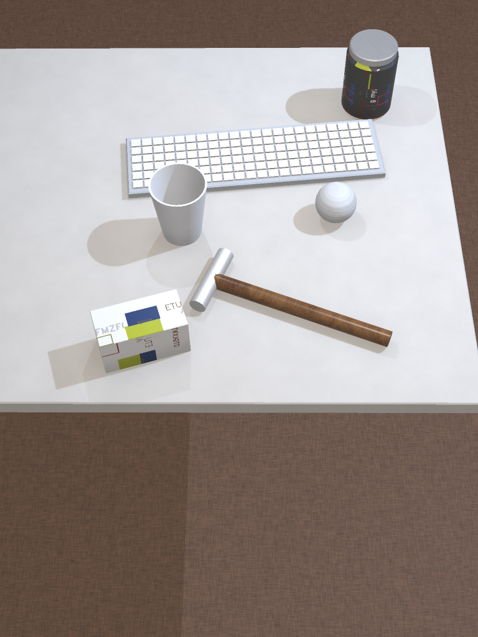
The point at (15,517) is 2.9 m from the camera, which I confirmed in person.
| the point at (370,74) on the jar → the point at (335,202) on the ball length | 0.35 m |
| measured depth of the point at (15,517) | 2.9 m |
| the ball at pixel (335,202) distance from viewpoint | 2.02 m |
